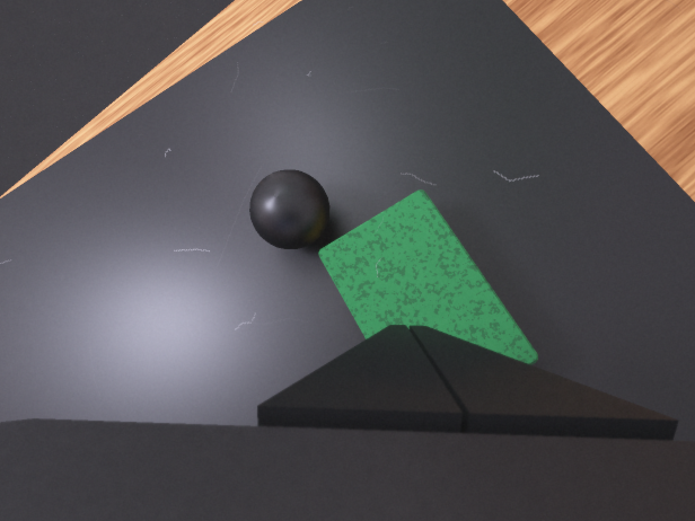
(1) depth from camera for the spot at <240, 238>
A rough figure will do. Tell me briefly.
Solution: The spot at <240, 238> is at a depth of 22 cm.
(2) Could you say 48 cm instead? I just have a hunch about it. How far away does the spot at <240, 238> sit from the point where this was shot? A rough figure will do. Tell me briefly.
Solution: The camera sees the spot at <240, 238> at a depth of 22 cm.
